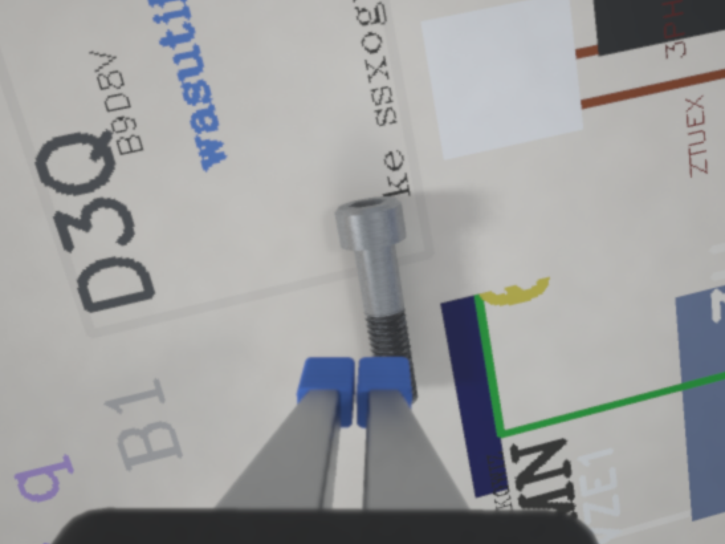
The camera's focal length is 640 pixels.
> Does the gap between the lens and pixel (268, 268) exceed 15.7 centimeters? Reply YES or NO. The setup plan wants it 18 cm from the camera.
YES
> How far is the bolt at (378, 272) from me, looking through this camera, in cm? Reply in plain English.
The distance between the lens and the bolt at (378, 272) is 23.4 centimeters.
